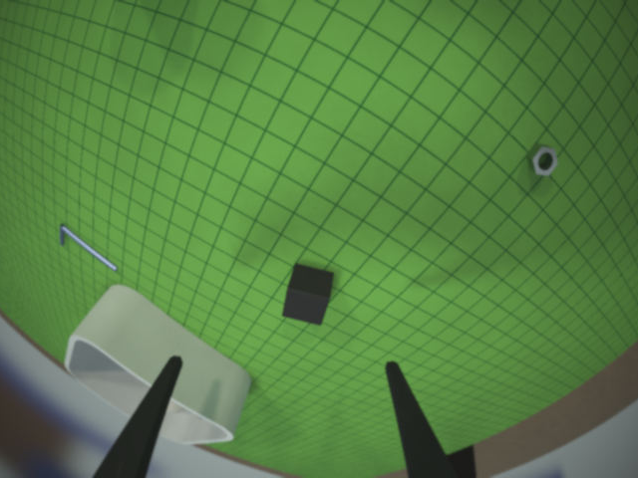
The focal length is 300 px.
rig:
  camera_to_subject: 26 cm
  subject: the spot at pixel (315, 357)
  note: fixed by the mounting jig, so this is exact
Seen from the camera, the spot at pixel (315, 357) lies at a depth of 26 cm.
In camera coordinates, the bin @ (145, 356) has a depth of 22 cm.
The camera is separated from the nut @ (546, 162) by 13.7 cm.
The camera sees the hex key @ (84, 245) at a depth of 22.3 cm.
